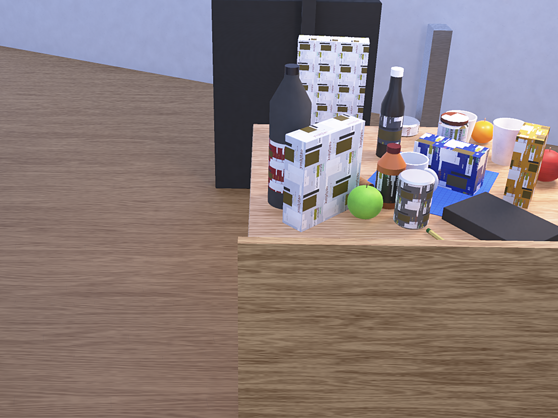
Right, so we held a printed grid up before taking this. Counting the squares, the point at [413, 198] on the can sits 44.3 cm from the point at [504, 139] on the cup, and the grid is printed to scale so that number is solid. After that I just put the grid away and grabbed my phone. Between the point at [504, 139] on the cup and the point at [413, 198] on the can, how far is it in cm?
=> 44.3
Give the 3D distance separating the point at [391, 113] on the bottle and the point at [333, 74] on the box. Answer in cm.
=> 18.2
